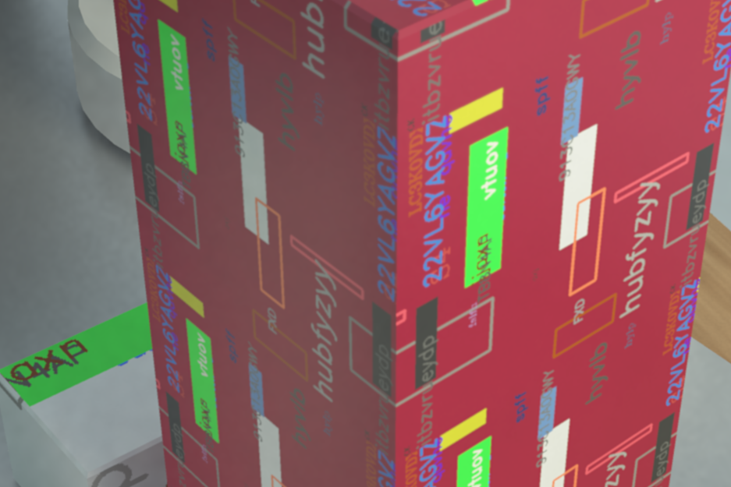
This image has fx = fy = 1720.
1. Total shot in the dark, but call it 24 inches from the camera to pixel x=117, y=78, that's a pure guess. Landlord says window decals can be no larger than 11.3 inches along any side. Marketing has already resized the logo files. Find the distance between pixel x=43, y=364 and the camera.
16 inches
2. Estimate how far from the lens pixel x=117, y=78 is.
20.4 inches
